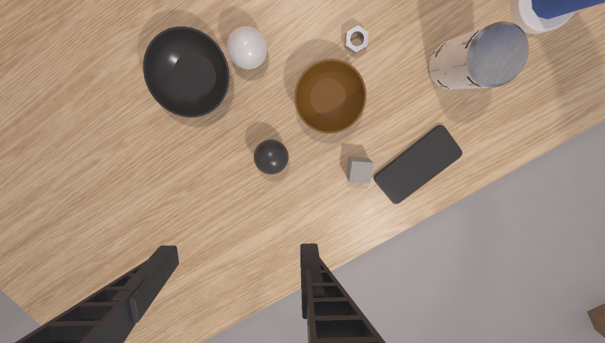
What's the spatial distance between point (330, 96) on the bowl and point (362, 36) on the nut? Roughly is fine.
10 centimeters.
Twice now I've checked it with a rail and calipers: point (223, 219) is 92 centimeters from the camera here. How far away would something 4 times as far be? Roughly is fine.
368 centimeters.
